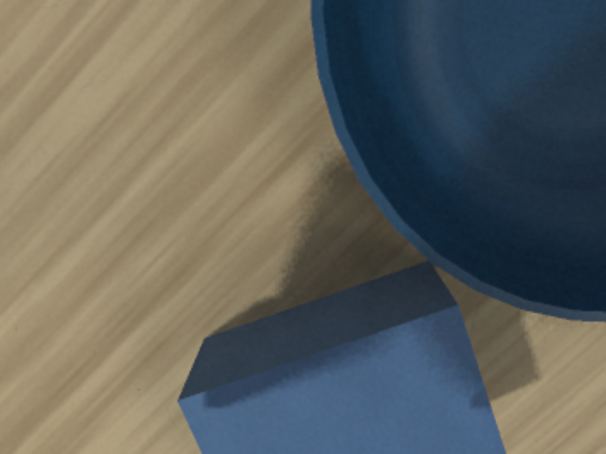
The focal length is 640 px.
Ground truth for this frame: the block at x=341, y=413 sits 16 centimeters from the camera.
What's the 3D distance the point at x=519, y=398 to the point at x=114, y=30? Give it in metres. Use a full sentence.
The direct distance between the point at x=519, y=398 and the point at x=114, y=30 works out to 0.165 meters.
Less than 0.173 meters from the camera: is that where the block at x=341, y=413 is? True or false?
True
